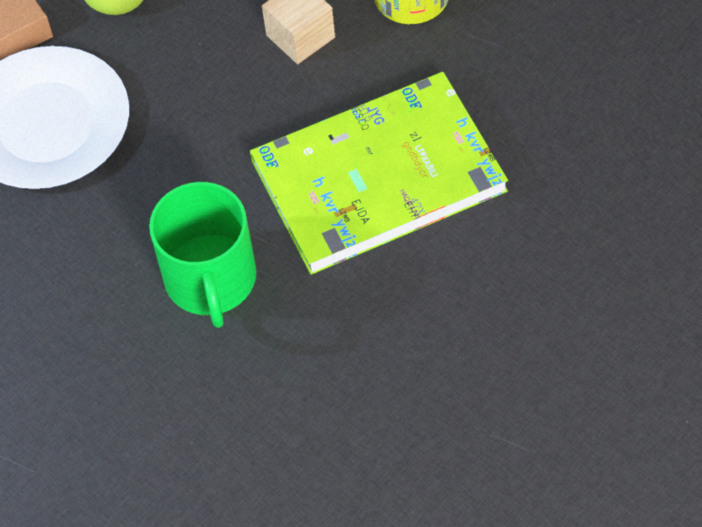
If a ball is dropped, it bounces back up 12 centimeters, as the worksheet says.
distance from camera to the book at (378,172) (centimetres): 189
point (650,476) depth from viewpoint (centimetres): 174
